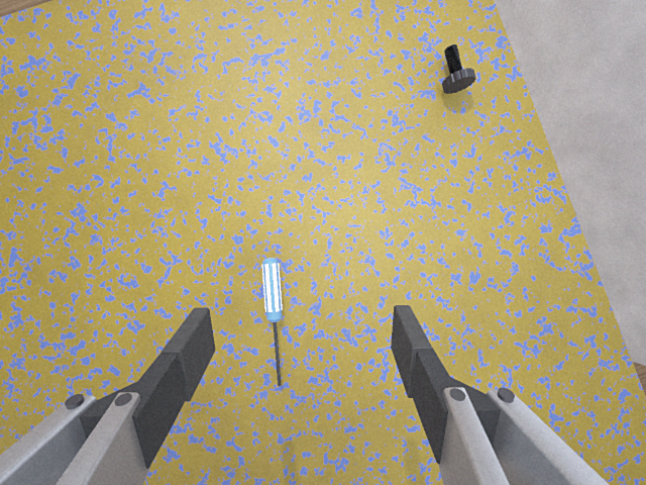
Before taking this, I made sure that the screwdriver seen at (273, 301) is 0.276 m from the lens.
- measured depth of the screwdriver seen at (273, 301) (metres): 0.276
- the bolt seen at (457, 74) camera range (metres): 0.274
